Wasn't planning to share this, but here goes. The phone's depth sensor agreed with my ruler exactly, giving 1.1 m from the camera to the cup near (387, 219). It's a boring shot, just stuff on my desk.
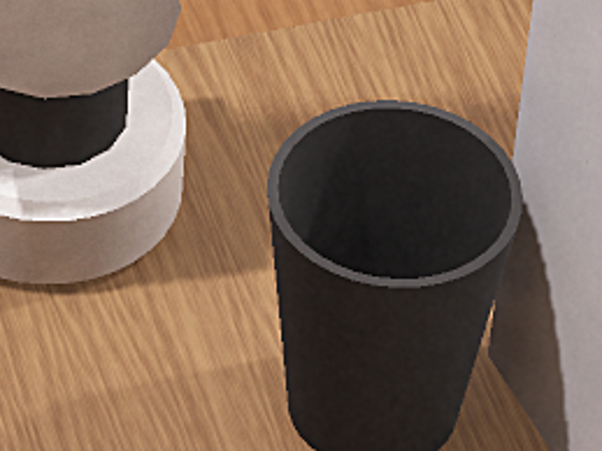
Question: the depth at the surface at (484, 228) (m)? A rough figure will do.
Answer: The camera sees the surface at (484, 228) at a depth of 1.1 m.

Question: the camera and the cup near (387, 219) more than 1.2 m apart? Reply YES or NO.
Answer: NO

